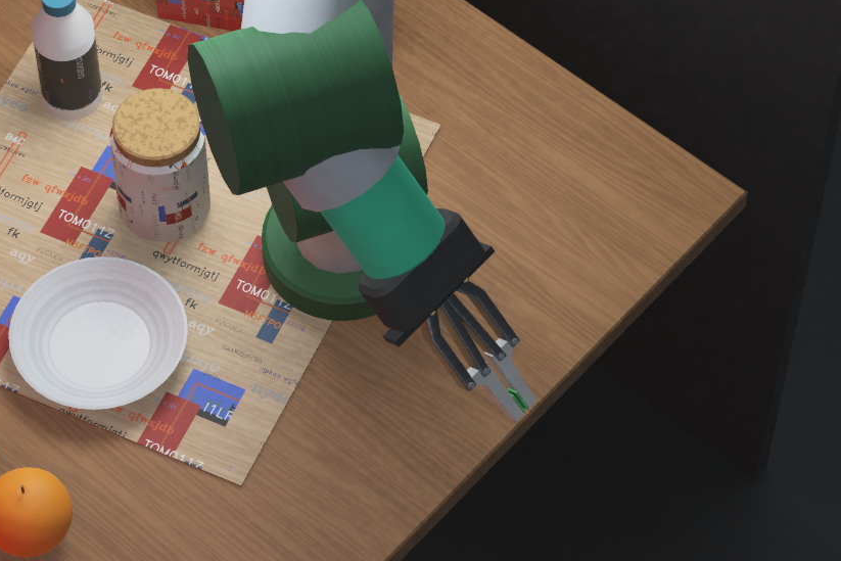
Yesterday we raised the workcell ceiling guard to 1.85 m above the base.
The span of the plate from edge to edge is 0.15 m.
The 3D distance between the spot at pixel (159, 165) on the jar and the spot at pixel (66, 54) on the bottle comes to 0.16 m.
